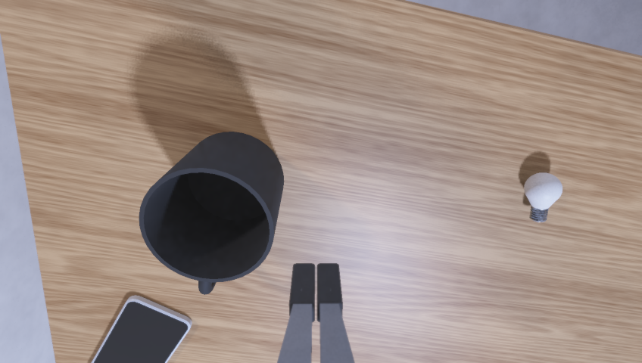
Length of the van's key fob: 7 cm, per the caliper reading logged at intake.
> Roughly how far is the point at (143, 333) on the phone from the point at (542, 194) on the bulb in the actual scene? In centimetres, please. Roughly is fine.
42 cm
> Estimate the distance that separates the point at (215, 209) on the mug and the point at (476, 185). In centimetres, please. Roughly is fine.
24 cm
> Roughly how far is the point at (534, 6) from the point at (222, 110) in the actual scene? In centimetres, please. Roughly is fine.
87 cm
